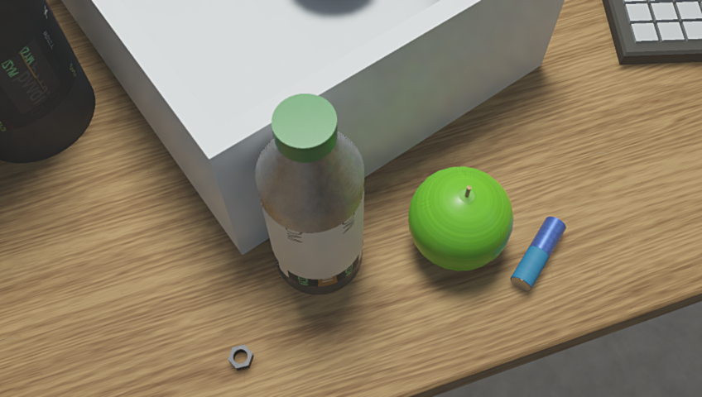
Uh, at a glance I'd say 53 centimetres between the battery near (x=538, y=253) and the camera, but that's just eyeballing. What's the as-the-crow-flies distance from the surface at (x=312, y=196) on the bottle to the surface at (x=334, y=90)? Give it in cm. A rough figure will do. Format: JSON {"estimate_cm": 7}
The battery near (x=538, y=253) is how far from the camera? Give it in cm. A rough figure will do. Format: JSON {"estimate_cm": 45}
